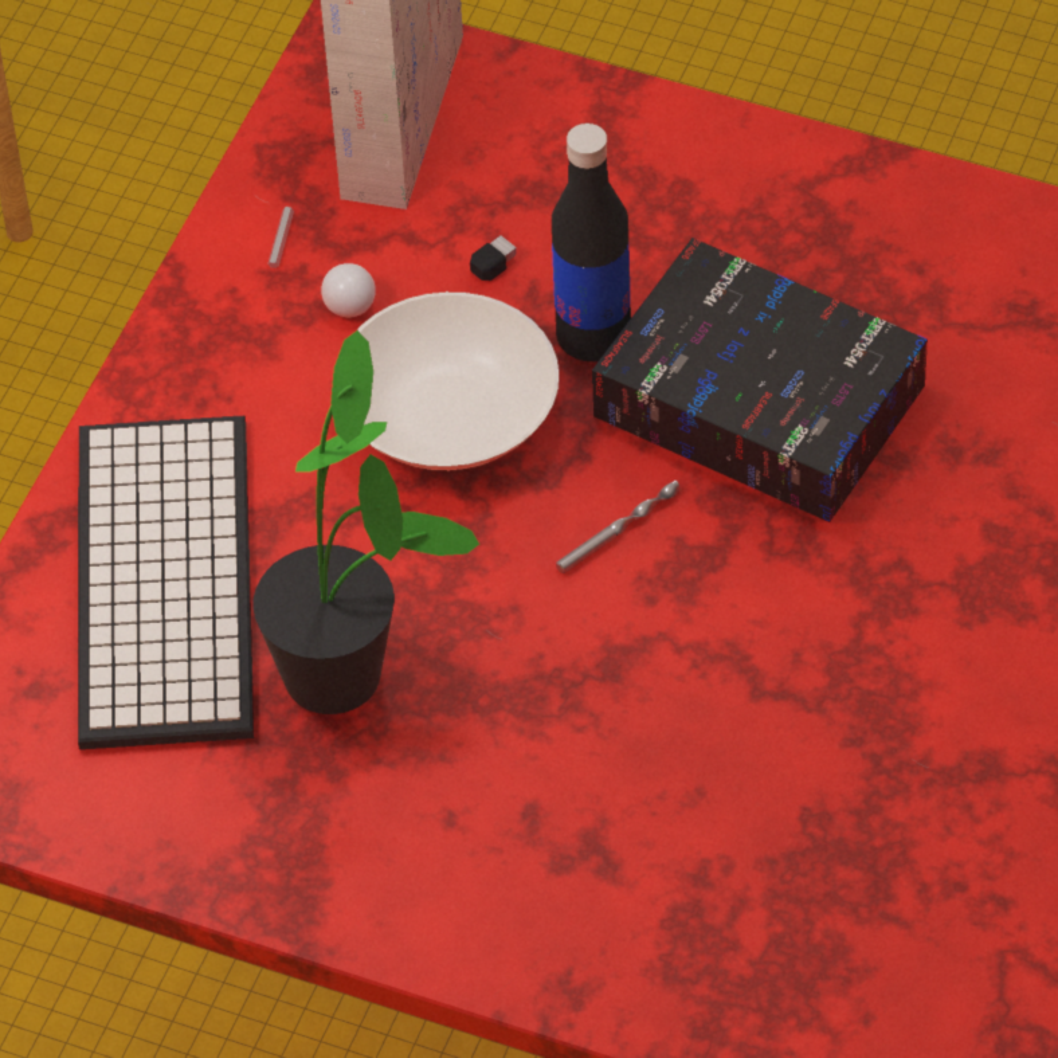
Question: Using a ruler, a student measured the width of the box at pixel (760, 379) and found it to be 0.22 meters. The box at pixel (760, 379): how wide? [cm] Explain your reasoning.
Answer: True span ≈ 22.0 cm (from the question)
No estimate is needed, so the answer is 22.0 cm.
